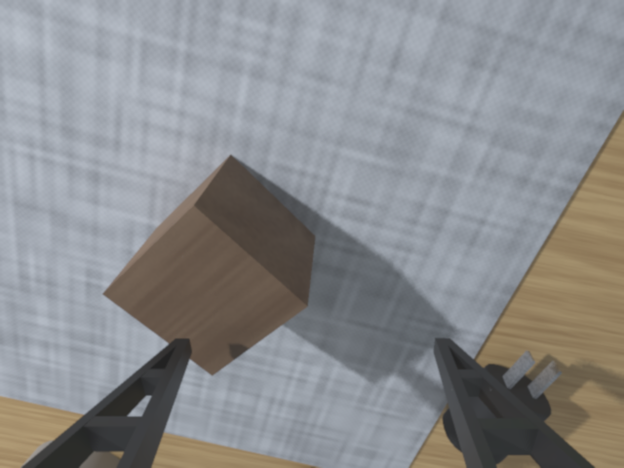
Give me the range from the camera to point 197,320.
13.6 centimeters
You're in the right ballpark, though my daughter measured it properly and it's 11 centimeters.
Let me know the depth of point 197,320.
11 centimeters
